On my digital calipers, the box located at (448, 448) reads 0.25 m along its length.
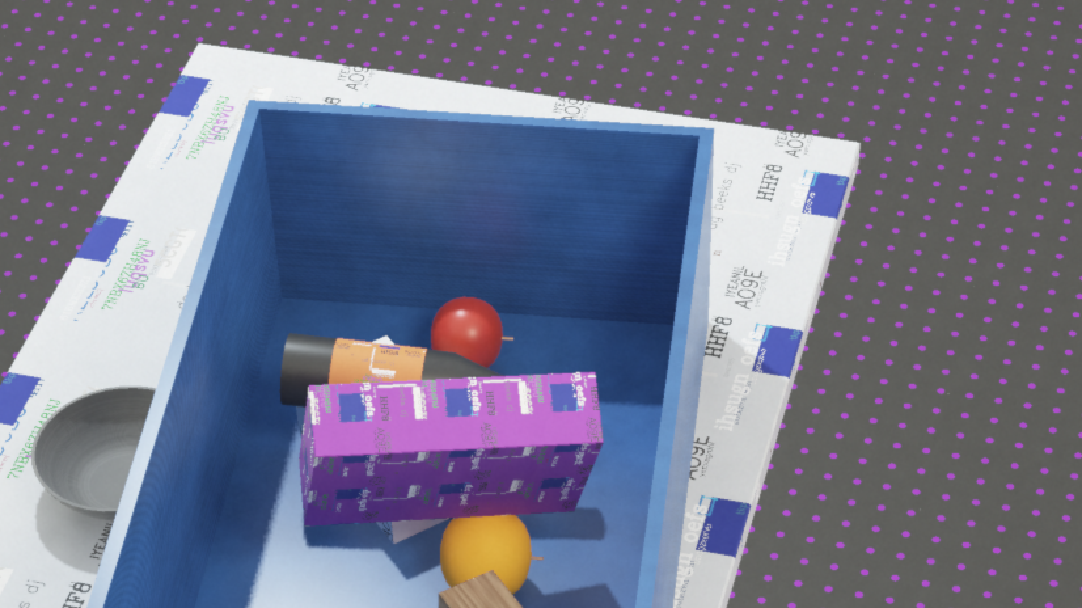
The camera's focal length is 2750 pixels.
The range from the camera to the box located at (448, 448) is 2.23 m.
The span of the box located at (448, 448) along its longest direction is 0.25 m.
